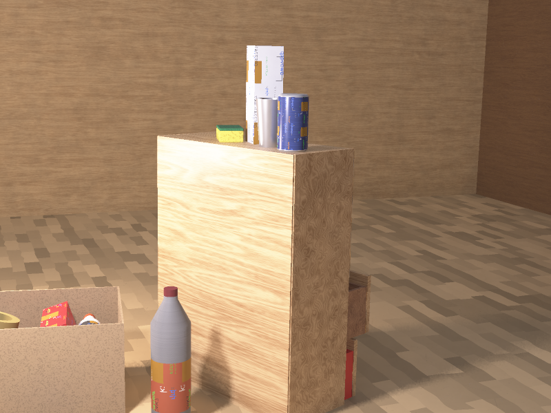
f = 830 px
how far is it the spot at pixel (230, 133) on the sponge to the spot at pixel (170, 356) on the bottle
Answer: 53 centimetres
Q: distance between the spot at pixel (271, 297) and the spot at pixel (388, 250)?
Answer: 176 centimetres
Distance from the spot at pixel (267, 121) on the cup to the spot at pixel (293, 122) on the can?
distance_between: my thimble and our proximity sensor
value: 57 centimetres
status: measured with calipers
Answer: 9 centimetres
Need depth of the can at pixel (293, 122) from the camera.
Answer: 176 centimetres
